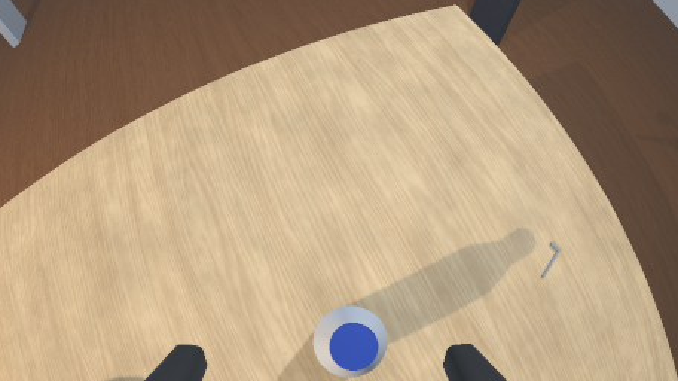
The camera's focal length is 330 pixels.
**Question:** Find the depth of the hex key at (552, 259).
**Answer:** about 33.3cm

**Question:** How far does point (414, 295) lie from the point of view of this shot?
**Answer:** about 32.3cm

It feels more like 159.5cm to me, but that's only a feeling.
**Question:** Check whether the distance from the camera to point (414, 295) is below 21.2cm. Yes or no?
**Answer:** no

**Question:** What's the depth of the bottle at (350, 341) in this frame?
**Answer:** about 18.7cm

